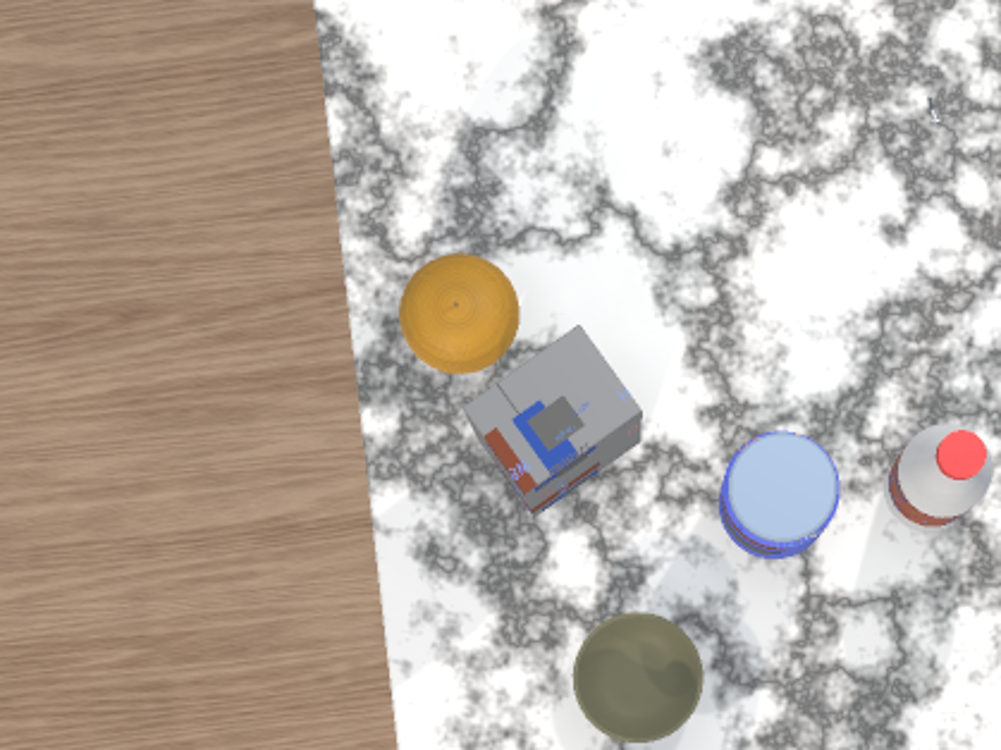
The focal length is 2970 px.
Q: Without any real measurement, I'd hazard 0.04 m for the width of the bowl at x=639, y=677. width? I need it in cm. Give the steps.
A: Depth: about 204.9 cm
Endpoints: (574, 677), (701, 677)
Size in the image = 701 - 574 = 127 px
Actual size = depth * size in the image / focal length = 204.9 * 127 / 2970 = 8.8 cm
